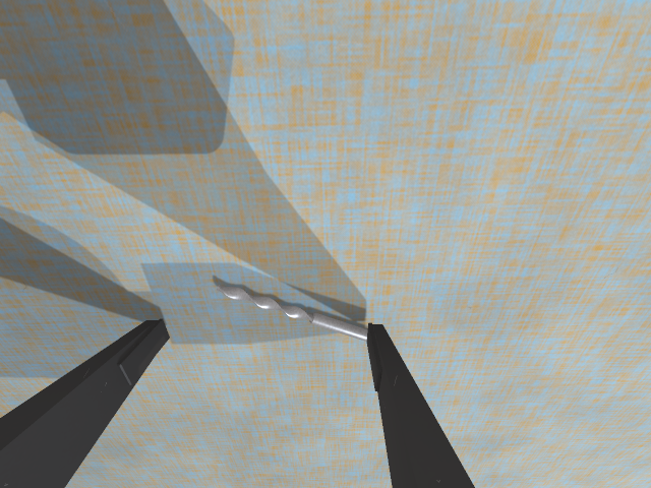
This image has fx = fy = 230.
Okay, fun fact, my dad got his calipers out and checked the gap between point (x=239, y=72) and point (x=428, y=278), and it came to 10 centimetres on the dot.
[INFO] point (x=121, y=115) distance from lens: 7 centimetres.
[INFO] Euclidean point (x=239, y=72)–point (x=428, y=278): 10 centimetres.
